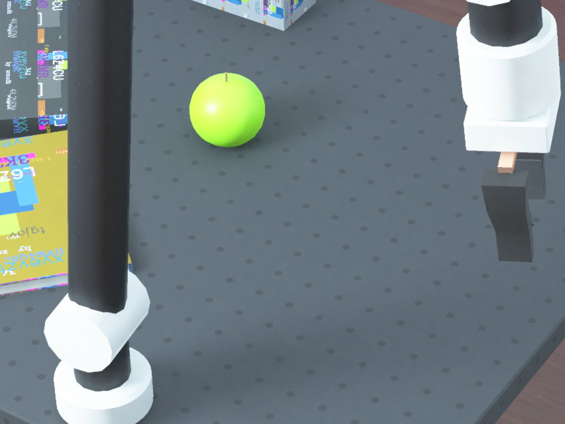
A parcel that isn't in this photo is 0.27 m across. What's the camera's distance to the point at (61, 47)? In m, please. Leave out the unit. 2.21
